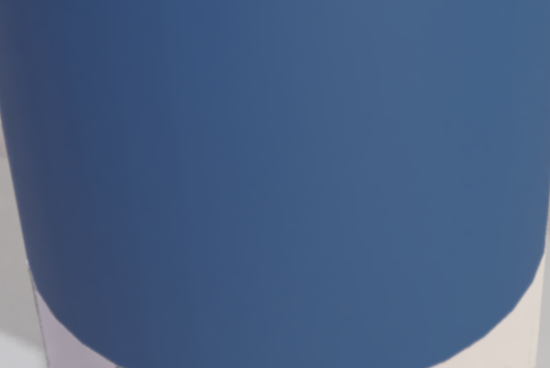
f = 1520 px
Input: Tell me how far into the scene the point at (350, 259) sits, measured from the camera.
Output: 20.8 cm
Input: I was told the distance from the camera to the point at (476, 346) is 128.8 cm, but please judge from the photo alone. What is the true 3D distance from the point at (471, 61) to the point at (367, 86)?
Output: 1.5 cm
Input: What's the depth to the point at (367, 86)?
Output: 19.1 cm
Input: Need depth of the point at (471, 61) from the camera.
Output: 19.7 cm
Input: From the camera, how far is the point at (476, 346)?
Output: 23.1 cm
